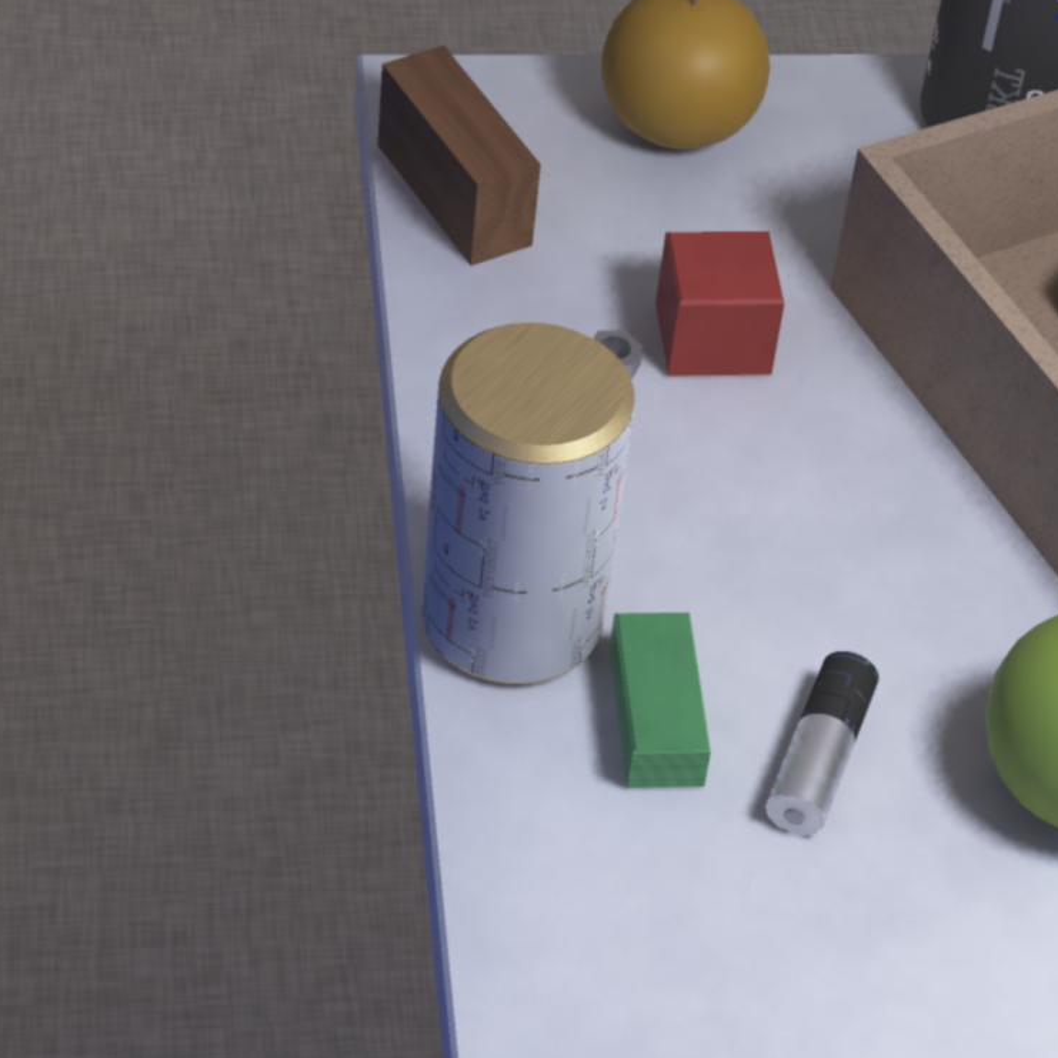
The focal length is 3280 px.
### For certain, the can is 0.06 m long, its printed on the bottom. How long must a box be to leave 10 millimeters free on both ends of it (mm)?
80 millimeters

